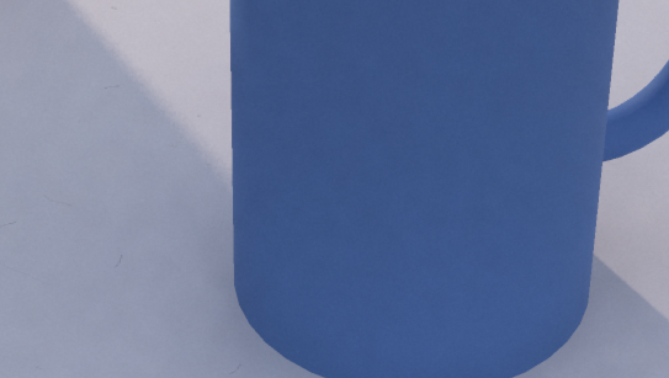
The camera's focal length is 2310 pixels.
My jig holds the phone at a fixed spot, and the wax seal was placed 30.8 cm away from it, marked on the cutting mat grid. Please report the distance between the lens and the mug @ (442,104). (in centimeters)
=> roughly 39.6 cm
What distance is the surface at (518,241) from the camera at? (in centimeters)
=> roughly 42 cm
